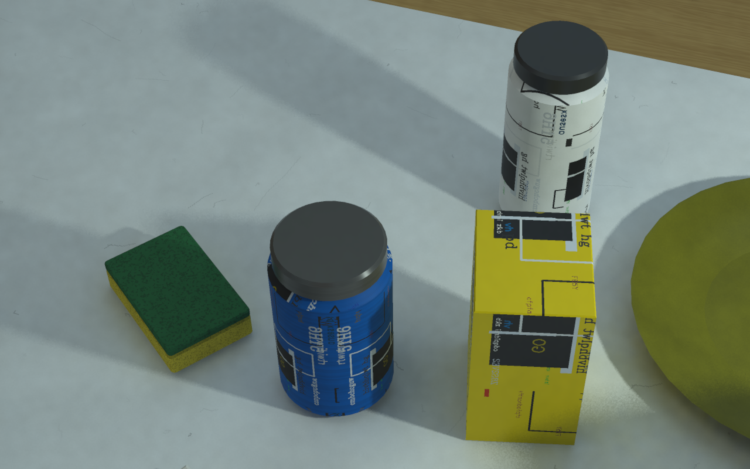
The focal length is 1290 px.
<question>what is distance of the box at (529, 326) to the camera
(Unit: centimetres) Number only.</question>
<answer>69.5</answer>
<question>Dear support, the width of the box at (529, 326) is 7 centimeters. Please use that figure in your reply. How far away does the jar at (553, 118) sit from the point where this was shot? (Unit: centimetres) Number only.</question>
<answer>84.2</answer>
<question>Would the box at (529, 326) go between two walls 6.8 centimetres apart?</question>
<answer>No</answer>
